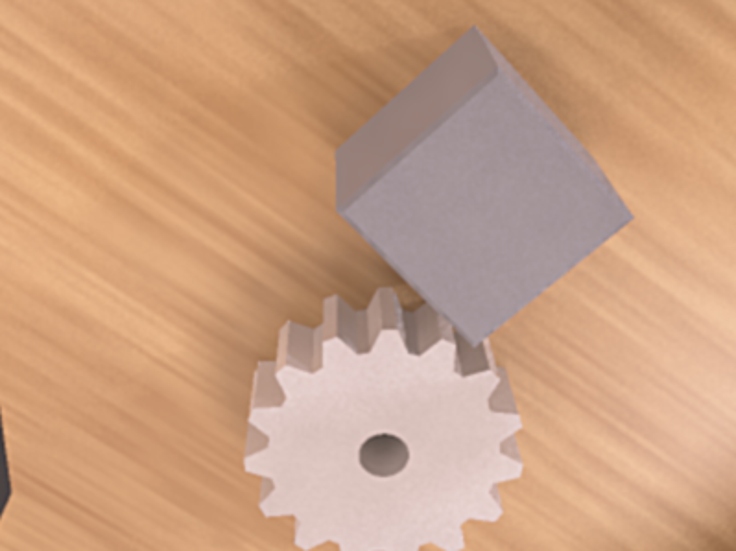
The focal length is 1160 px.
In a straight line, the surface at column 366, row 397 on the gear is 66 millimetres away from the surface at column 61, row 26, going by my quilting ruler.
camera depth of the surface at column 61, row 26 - 157 millimetres
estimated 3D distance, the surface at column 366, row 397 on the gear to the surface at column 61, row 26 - 66 millimetres
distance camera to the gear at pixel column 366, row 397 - 164 millimetres
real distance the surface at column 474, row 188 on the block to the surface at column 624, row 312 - 47 millimetres
